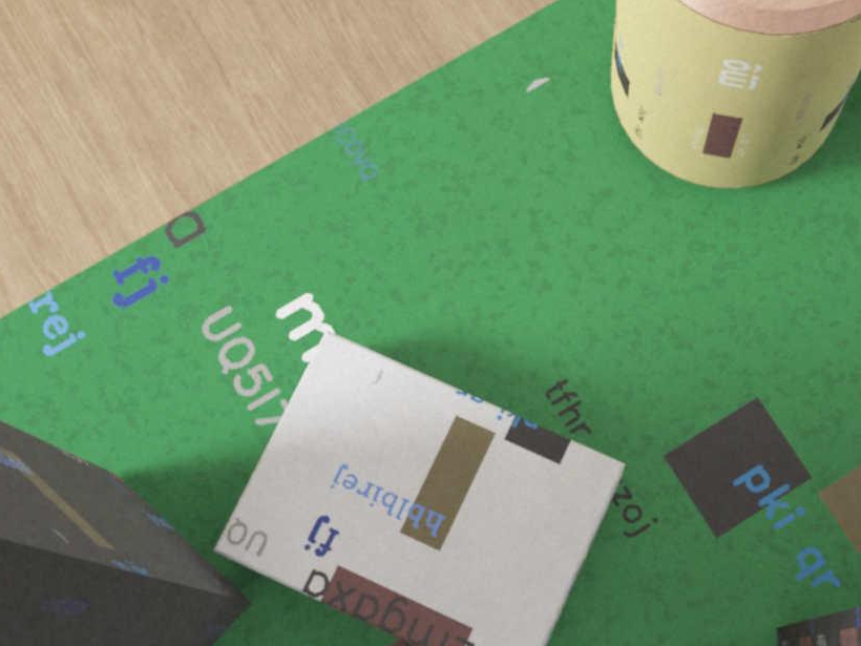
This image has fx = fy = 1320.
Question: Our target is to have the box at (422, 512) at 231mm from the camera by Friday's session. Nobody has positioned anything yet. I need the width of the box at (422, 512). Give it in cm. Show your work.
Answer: Distance from the camera ≈ 36.9 cm
Opposite edges: (271, 439), (574, 581)
Span in pixels = √((574 - 271)² + (581 - 439)²) = 335 px
Actual span = distance from the camera × span in pixels / focal length = 36.9 × 335 / 1320 = 9.4 cm
